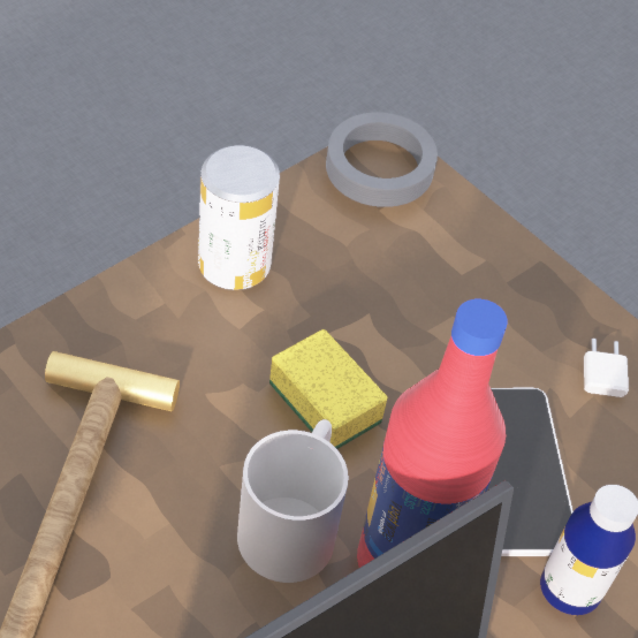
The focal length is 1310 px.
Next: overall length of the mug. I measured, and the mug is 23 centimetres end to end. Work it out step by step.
True size = 23.0 cm (your figure)
So the length is 23.0 cm.
